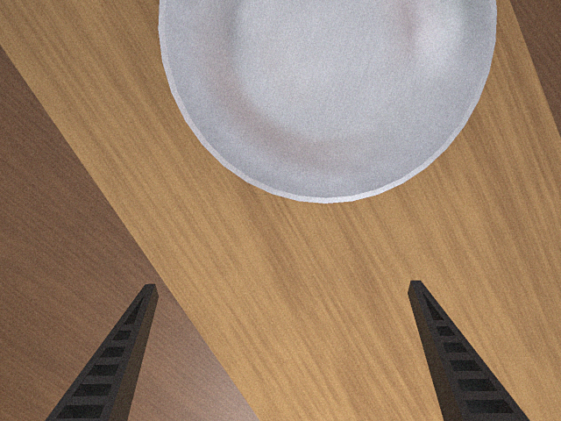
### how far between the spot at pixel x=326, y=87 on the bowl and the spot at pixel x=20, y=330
25.1 cm or so.

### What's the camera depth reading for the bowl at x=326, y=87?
Estimated at 25.7 cm.

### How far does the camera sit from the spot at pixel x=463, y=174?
Its depth is about 28.1 cm.

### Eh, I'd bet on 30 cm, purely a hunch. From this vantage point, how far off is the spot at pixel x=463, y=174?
It's 28.1 cm away.

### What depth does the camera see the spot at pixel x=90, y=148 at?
It's 25.6 cm away.

